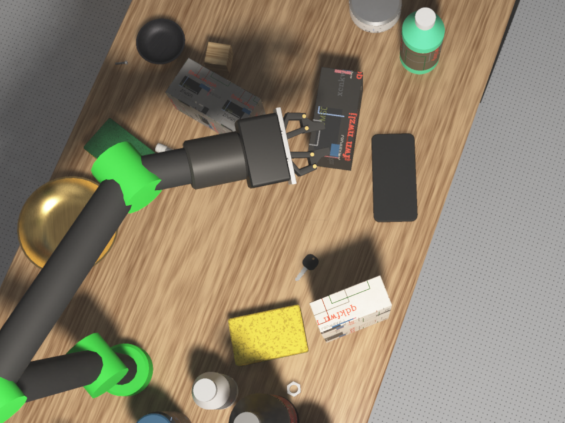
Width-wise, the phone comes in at 0.07 m.
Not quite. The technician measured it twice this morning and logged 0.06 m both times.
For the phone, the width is 0.06 m.
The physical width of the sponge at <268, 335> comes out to 0.06 m.
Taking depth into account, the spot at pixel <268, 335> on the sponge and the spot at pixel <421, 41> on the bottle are 0.44 m apart.
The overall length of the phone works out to 0.13 m.
